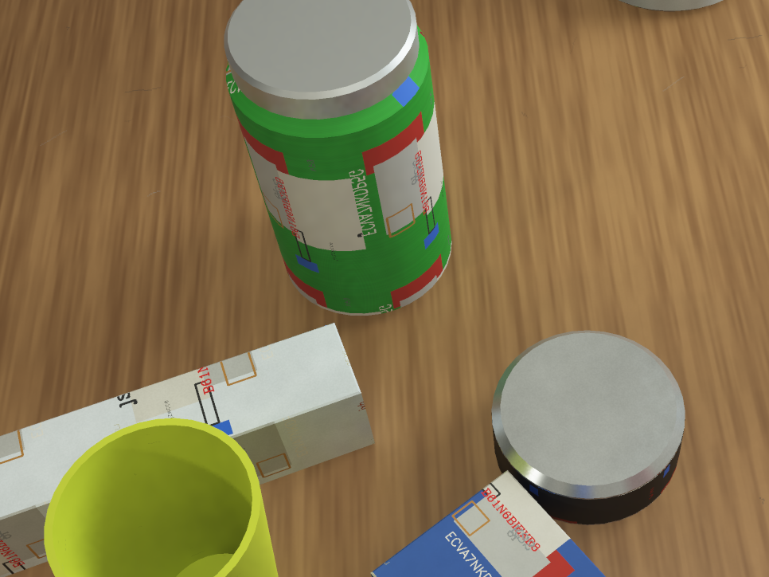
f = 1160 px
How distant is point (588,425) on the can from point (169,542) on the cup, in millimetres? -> 184 mm
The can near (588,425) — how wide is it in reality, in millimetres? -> 83 mm
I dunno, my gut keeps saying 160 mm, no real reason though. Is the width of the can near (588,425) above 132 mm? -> no
